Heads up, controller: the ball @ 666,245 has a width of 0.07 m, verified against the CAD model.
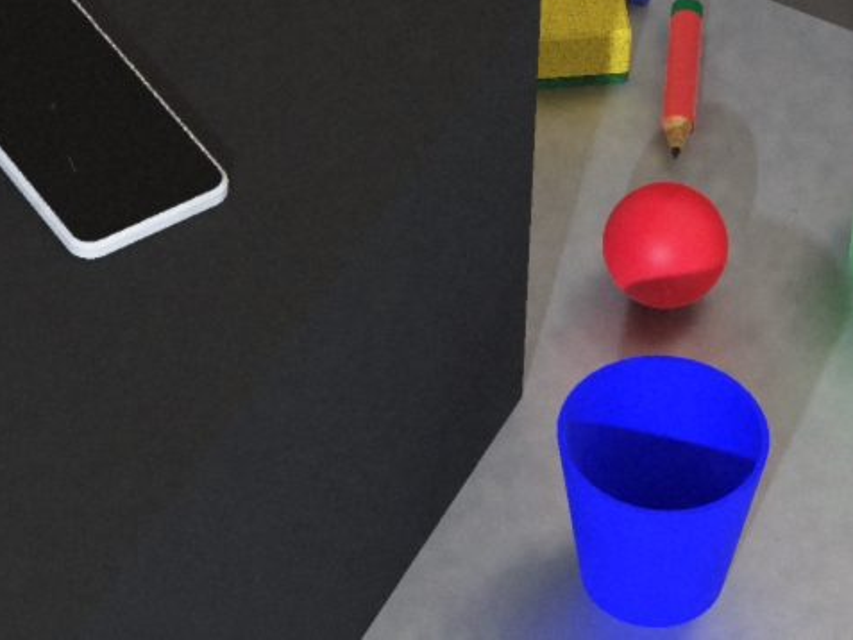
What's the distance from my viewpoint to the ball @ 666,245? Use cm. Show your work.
Physical size = 7.0 cm (from the question)
Opposite edges: (603, 245), (728, 245)
Size in the image = 728 - 603 = 125 px
Focal length ≈ 4370 px
Depth = focal length · physical size / size in the image = 4370 · 7.0 / 125 = 244.7 cm
